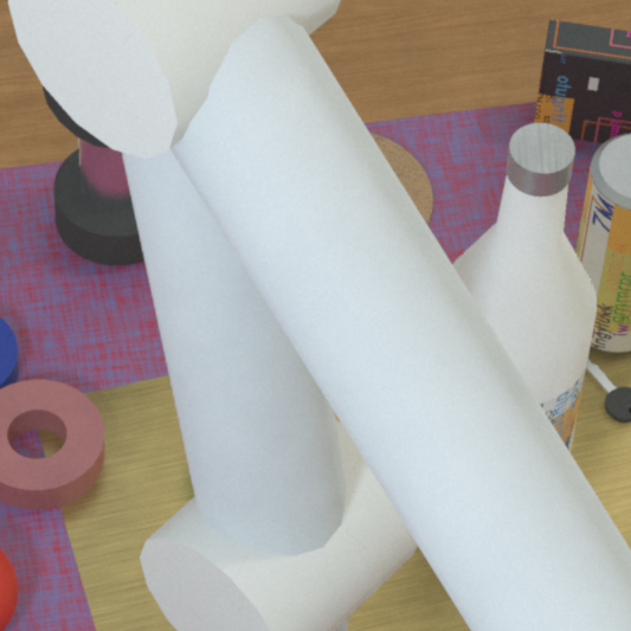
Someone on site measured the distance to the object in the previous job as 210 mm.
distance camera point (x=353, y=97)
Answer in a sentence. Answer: Point (x=353, y=97) has a depth from the camera of 3069 mm.
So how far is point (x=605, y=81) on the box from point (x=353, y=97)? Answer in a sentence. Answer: Measured in 3D, the distance from point (x=605, y=81) on the box to point (x=353, y=97) is 1311 mm.
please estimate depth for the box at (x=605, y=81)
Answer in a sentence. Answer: The range from the camera to the box at (x=605, y=81) is 1768 mm.
